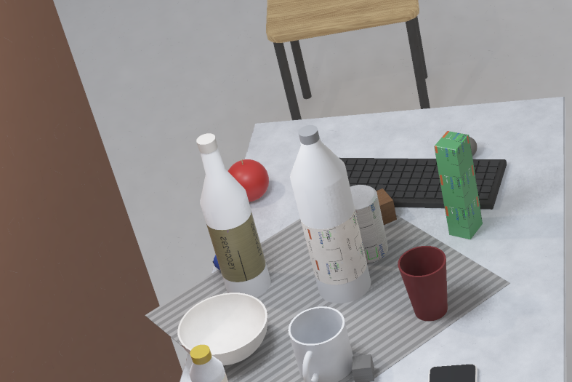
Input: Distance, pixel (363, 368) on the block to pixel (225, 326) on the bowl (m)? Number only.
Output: 0.28
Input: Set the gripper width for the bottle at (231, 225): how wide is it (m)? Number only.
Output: 0.07
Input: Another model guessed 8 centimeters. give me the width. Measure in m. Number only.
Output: 0.07
